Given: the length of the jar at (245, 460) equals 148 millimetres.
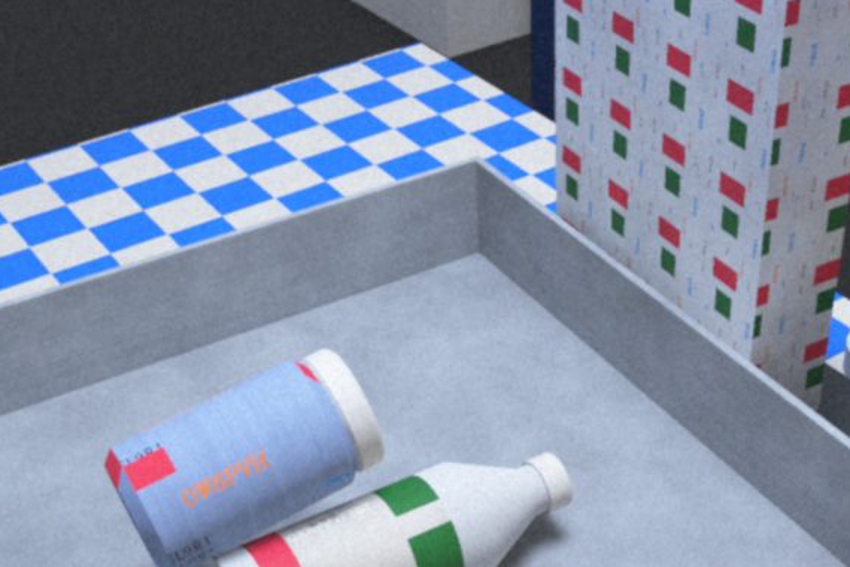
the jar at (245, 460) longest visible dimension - 148 millimetres
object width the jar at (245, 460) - 81 millimetres
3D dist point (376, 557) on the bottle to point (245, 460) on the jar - 98 millimetres
